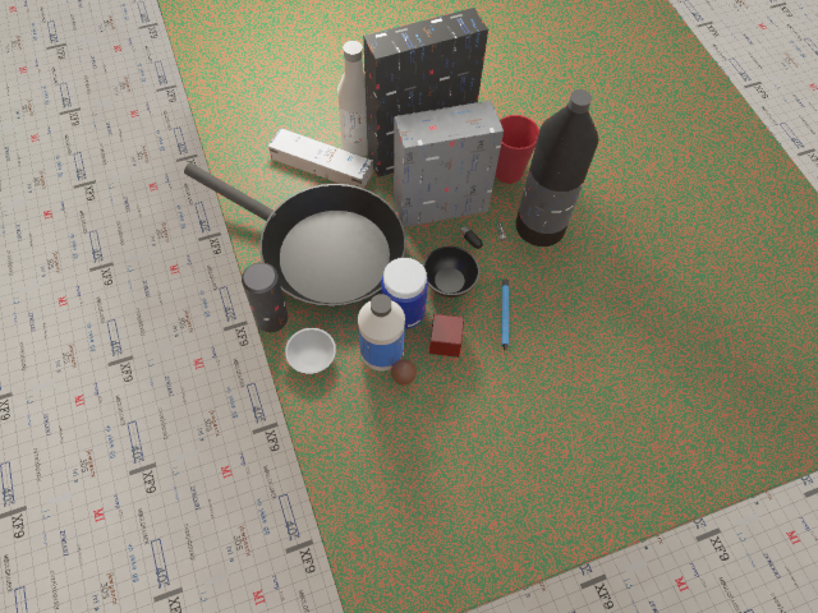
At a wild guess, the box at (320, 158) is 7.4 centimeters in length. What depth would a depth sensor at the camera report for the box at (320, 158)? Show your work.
True size ≈ 19.0 cm
Edges: (271, 142), (370, 177)
Apparent size = √((370 − 271)² + (177 − 142)²) = 105 px
Focal length ≈ 740 px
Distance from the camera = focal length × true size ÷ apparent size = 740 × 19.0 ÷ 105 = 133.9 cm
